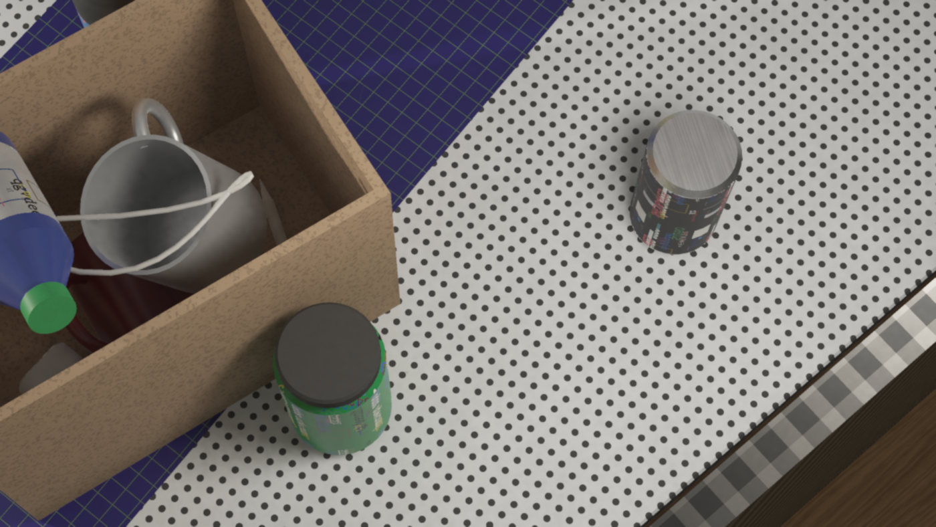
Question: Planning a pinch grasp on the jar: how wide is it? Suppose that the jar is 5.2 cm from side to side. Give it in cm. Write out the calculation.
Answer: True span = 5.2 cm, as given
So the width is 5.2 cm.
